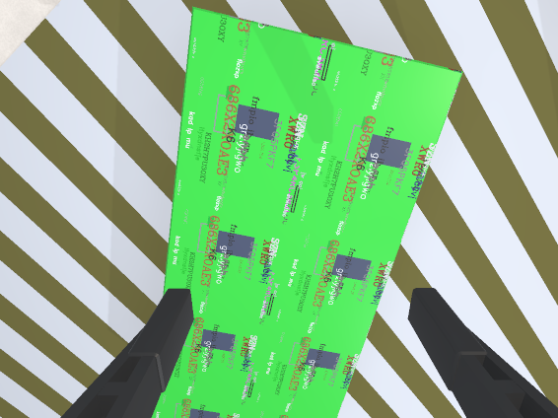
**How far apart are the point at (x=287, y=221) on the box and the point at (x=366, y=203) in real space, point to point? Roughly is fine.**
3 cm

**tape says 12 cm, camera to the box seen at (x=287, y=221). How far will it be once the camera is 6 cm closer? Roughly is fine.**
That comes to 6 cm.

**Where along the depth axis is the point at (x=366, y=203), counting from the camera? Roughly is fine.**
The depth is 12 cm.

